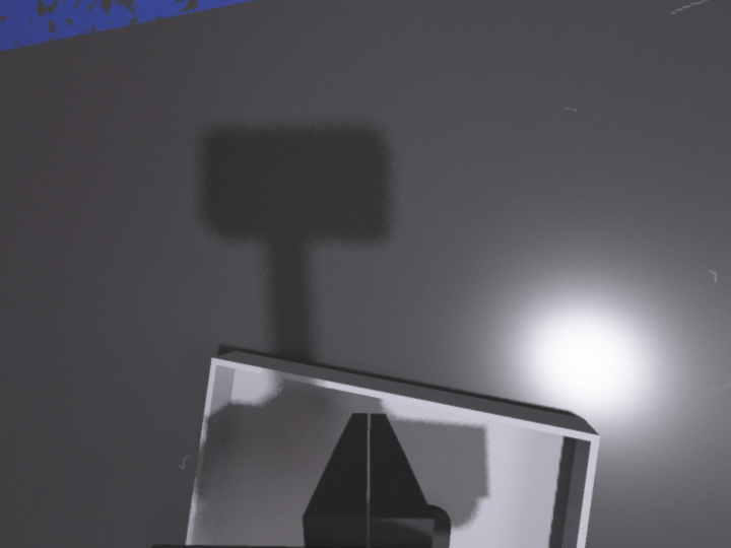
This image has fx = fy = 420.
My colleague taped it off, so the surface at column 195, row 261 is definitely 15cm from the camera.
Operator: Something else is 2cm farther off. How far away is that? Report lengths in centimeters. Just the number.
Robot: 17
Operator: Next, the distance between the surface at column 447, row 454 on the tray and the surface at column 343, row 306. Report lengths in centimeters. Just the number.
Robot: 5.4
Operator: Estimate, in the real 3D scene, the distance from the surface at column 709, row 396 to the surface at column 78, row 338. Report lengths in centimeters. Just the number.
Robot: 20.6
